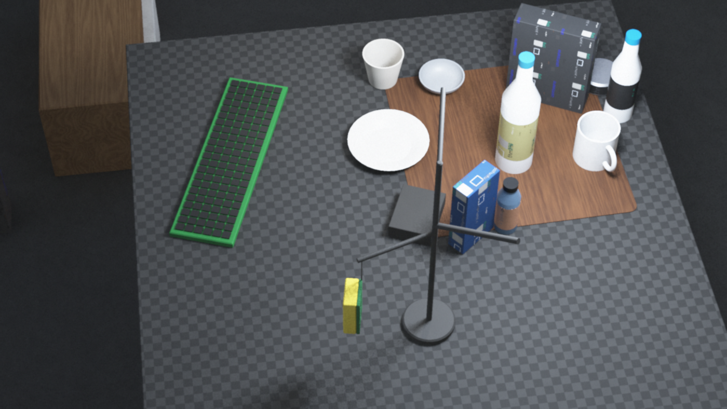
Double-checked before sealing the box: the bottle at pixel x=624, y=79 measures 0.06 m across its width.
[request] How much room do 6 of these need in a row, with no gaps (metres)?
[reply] 0.36 m
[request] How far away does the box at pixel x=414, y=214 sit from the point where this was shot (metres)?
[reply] 2.95 m
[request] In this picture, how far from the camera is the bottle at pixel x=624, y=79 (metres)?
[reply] 3.04 m
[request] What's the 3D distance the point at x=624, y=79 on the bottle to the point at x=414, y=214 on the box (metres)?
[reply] 0.53 m
